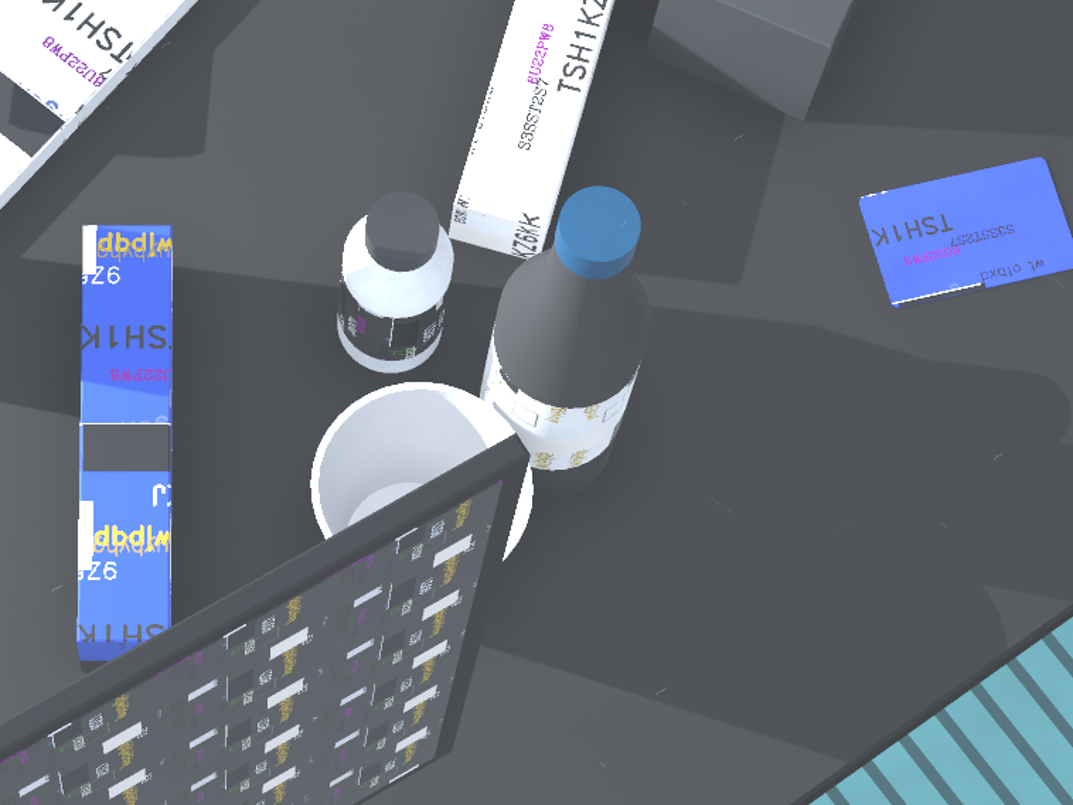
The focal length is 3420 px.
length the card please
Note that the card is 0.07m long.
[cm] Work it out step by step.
Actual size = 7.0 cm (from the question)
No estimate is needed, so the answer is 7.0 cm.
